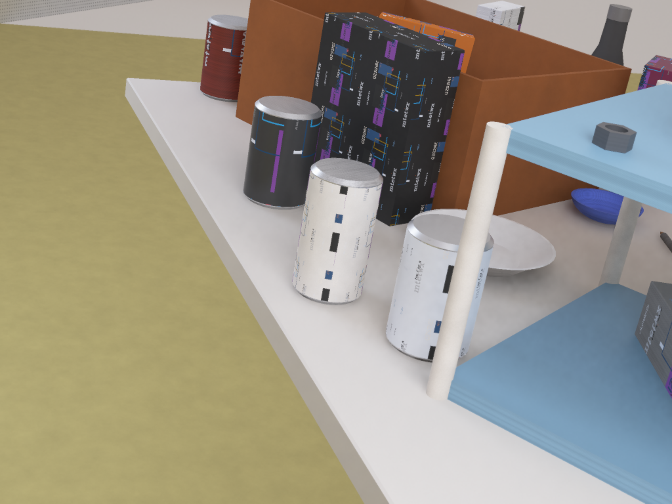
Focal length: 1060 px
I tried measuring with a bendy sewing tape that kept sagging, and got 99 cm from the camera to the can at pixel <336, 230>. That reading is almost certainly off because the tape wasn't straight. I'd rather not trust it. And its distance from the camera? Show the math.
True size ≈ 6.4 cm
Endpoints: (301, 225), (371, 237)
Size in the image = √((371 - 301)² + (237 - 225)²) = 71 px
Depth = focal length · true size / size in the image = 1060 · 6.4 / 71 = 95.5 cm
